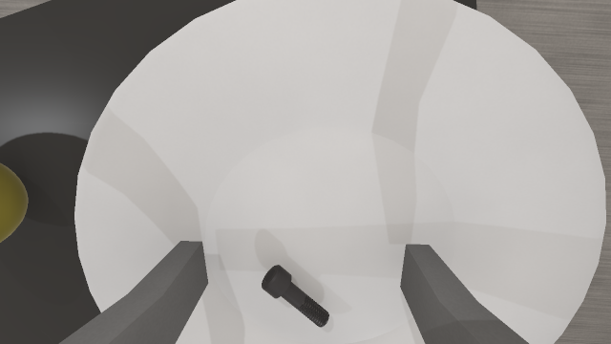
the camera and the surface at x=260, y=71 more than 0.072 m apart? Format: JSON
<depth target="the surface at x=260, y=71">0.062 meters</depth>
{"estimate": false}
